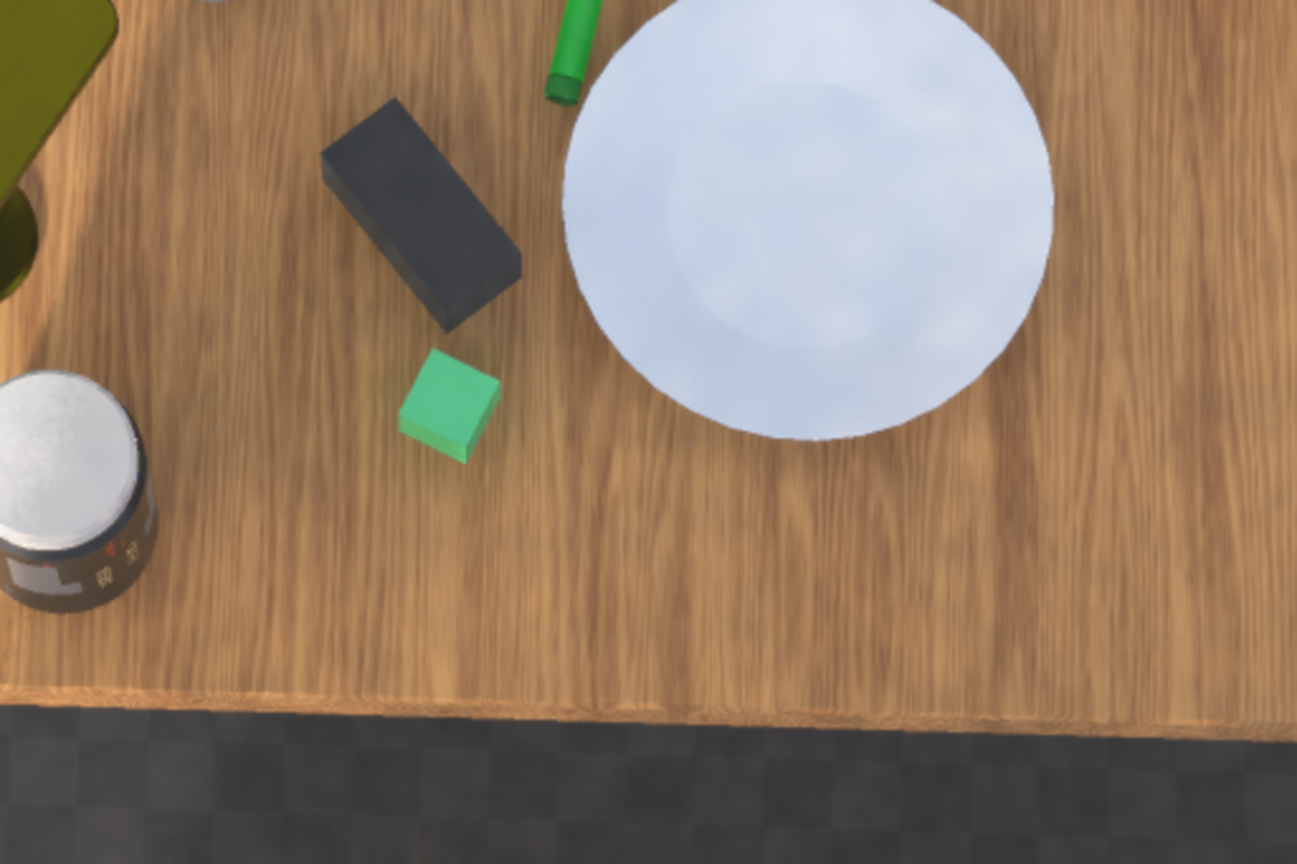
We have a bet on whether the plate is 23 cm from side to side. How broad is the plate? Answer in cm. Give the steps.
Distance from the camera ≈ 270.4 cm
Endpoints: (638, 32), (978, 373)
Size in the image = √((978 - 638)² + (373 - 32)²) = 482 px
Focal length ≈ 7050 px
Physical size = distance from the camera · size in the image / focal length = 270.4 · 482 / 7050 = 18.5 cm
